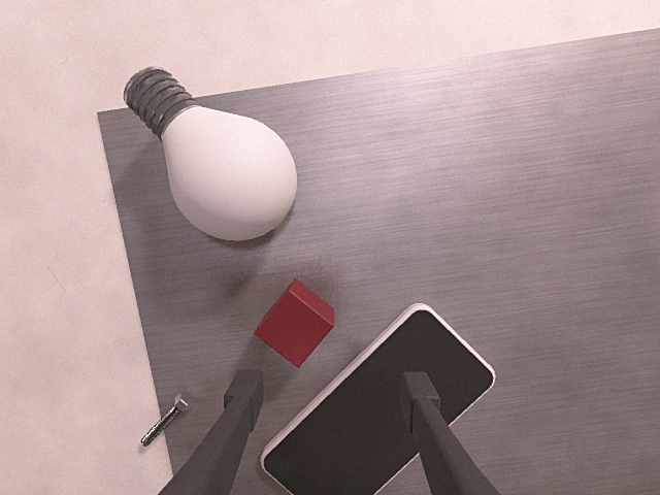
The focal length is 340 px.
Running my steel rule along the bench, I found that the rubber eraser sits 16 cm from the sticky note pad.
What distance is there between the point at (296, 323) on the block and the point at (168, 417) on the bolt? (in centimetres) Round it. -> ~11 cm
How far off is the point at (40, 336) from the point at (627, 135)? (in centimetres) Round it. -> ~37 cm
